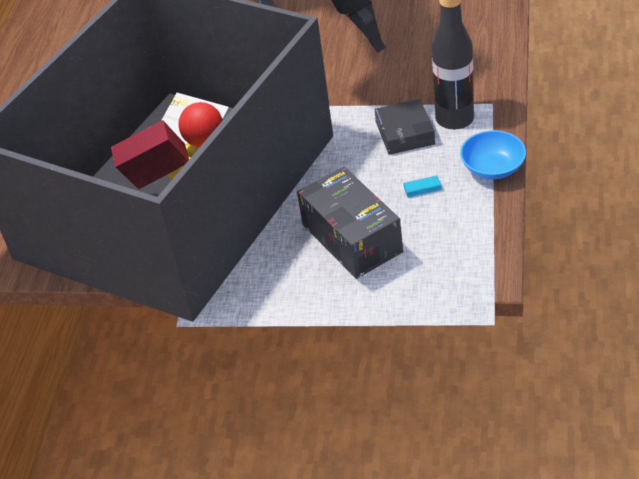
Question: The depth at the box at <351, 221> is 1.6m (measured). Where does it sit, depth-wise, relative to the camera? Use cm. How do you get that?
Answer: Distance ≈ 160.0 cm (from the question)
There's nothing to calculate: the depth is 160.0 cm.
